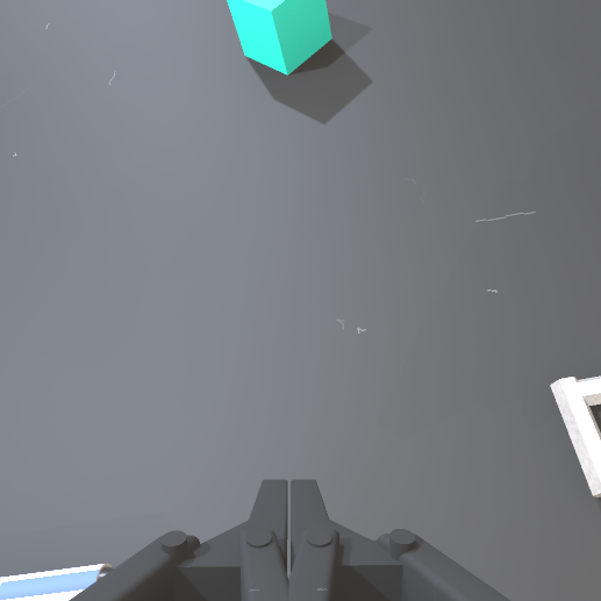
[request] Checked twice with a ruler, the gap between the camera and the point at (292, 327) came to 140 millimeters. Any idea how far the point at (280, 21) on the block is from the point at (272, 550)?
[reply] Straight line: 168 millimeters.
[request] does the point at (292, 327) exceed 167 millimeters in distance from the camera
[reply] No
